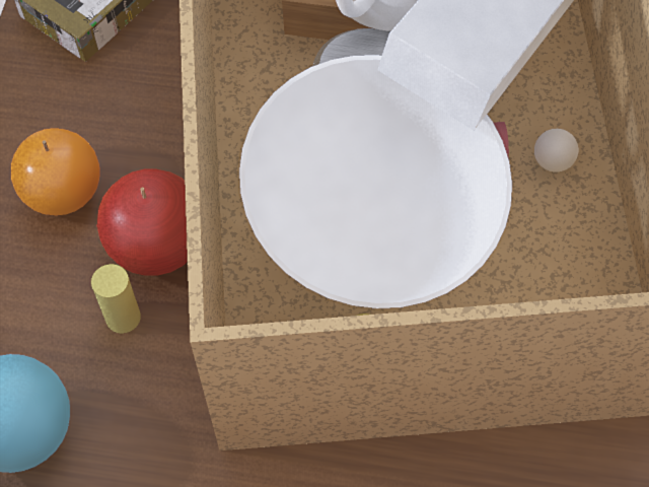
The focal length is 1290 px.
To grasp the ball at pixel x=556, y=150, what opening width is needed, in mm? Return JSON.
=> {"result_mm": 30}
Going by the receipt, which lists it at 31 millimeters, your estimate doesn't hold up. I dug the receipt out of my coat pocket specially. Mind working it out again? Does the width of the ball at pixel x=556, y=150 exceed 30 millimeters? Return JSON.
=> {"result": true}
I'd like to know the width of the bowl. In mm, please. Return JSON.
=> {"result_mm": 172}
